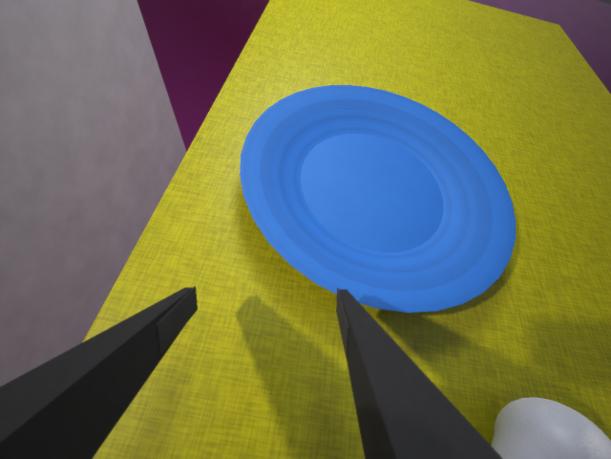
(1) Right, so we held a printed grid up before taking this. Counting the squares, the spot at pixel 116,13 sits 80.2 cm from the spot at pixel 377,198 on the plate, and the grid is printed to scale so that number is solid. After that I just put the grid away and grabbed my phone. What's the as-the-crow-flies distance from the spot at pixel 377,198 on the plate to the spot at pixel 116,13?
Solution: 80.2 cm
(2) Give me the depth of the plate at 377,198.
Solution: 25 cm
